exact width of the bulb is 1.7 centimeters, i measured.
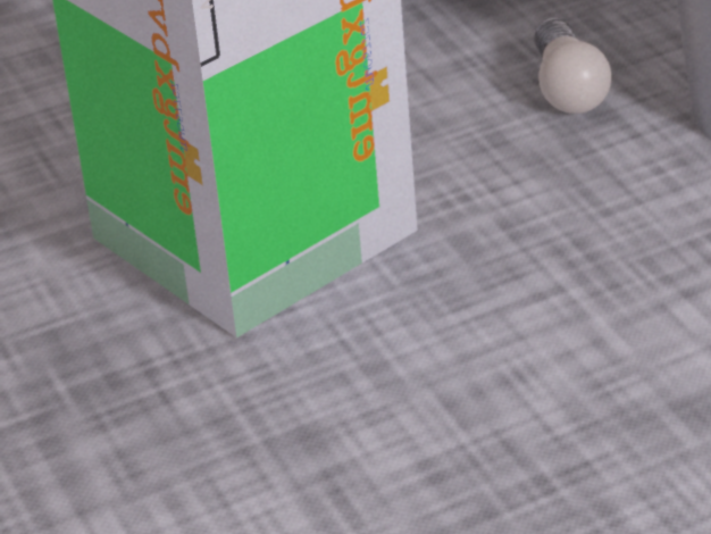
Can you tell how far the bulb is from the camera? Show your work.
True size ≈ 1.7 cm, as given
Edges: (543, 94), (587, 43)
Size in pixels = sqrt((587 - 543)^2 + (94 - 43)^2) = 67 px
Focal length ≈ 2260 px
Depth = focal length * true size / size in pixels = 2260 * 1.7 / 67 = 57.3 cm
